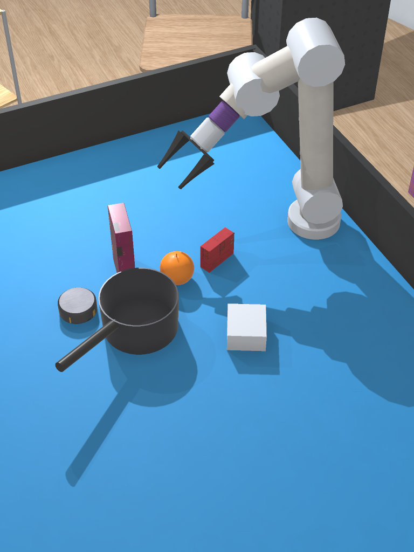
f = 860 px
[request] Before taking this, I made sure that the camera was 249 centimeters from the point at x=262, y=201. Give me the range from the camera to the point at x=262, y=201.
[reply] 249 centimeters
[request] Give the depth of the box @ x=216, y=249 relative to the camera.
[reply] 226 centimeters
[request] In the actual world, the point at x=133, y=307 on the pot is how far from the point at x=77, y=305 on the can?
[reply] 14 centimeters
